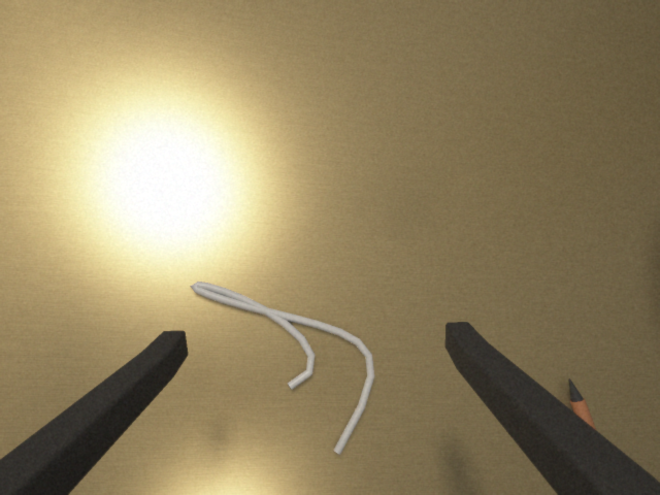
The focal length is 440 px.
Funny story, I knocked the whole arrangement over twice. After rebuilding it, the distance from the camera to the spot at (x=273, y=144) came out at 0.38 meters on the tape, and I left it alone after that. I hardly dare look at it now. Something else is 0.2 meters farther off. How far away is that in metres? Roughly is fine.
0.58
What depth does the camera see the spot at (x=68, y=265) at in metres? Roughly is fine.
0.33
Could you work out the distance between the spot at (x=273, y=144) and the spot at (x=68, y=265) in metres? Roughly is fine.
0.18
